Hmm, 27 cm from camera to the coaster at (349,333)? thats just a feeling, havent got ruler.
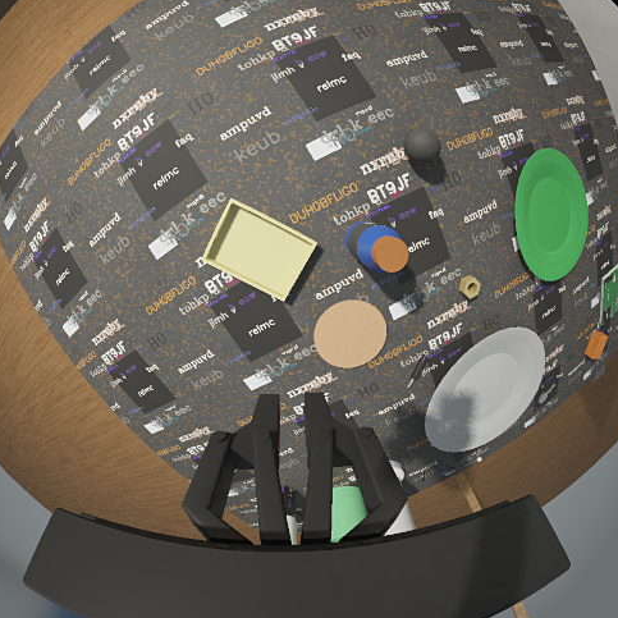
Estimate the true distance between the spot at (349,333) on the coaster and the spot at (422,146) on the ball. I'd say 23.8 cm.
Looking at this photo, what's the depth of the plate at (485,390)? Depth: 41.7 cm.
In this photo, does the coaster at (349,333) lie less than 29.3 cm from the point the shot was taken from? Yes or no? No.
